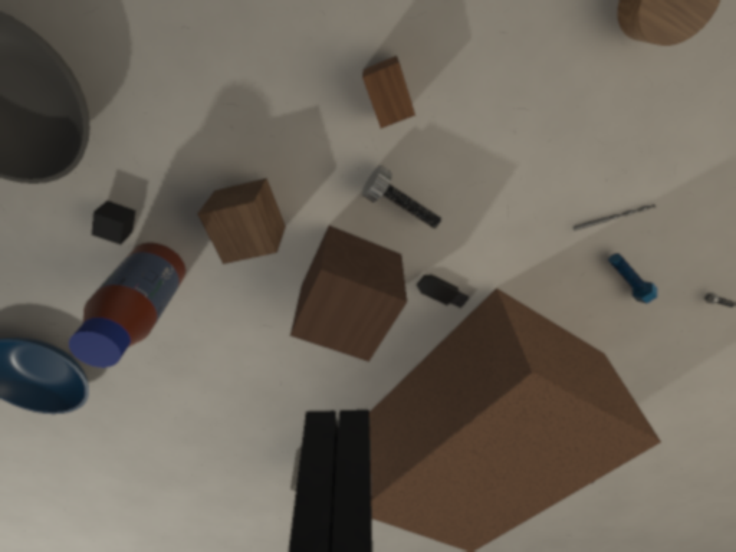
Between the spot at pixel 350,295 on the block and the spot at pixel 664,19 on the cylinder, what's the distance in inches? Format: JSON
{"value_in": 9}
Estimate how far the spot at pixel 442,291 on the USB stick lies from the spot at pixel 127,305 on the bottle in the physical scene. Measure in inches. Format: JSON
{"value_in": 9}
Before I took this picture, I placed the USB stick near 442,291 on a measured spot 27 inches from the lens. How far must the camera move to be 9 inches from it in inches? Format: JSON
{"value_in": 18}
